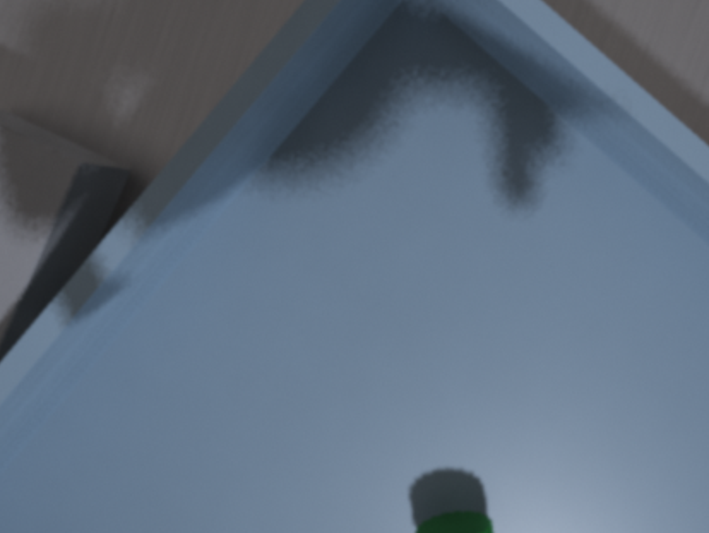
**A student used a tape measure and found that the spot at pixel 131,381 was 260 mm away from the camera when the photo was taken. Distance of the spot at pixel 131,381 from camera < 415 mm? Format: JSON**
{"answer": true}

